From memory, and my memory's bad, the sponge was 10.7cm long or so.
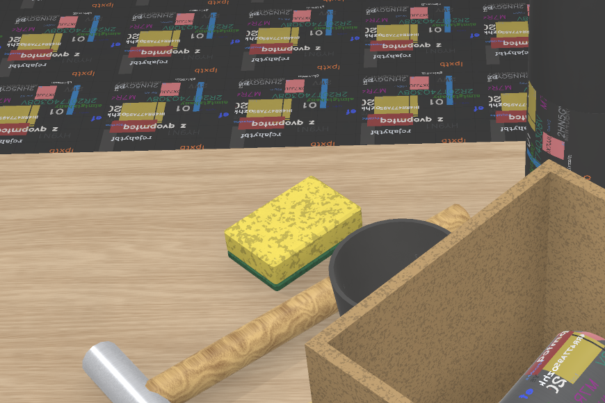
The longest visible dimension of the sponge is 9.1cm.
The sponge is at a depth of 101.3cm.
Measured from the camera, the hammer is 92.8cm away.
